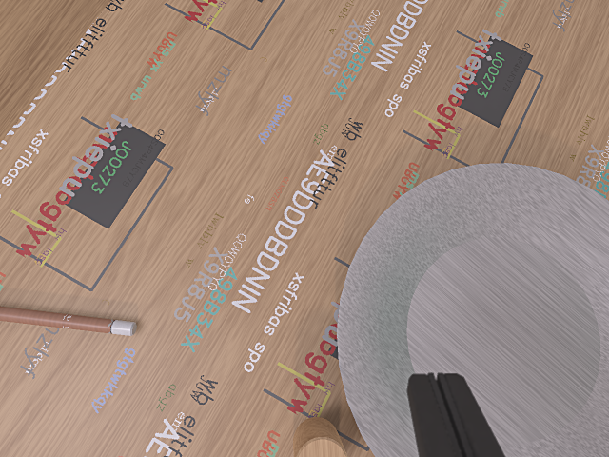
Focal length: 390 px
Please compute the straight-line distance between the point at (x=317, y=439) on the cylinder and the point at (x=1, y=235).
0.265 m
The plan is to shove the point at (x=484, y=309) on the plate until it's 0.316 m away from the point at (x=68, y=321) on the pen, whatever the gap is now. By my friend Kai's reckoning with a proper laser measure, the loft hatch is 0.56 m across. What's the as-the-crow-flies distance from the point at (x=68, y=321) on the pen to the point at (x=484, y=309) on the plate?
0.298 m
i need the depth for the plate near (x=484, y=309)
0.291 m
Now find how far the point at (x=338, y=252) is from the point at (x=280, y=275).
0.047 m
